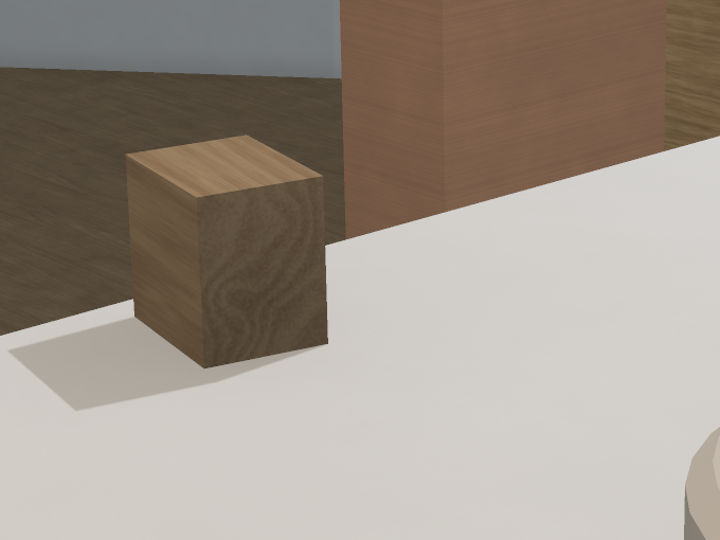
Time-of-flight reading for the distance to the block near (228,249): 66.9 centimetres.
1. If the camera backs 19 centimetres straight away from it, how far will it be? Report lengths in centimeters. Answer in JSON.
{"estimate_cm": 85.9}
